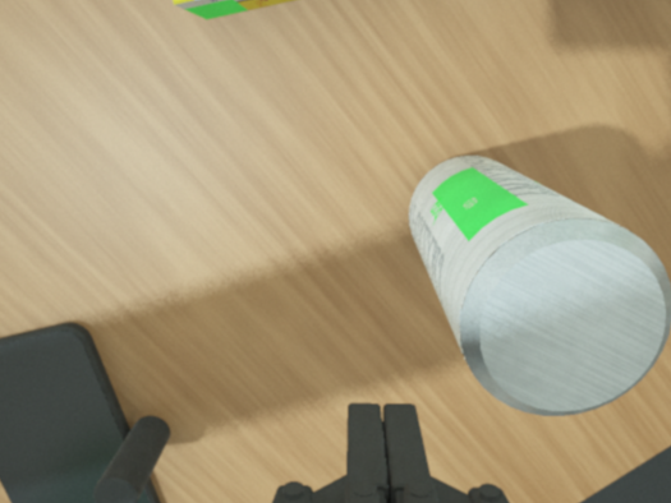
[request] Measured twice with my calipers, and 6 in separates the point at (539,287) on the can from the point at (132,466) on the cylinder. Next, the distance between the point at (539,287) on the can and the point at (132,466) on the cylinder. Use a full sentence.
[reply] The 3D distance between the point at (539,287) on the can and the point at (132,466) on the cylinder comes to 6 in.
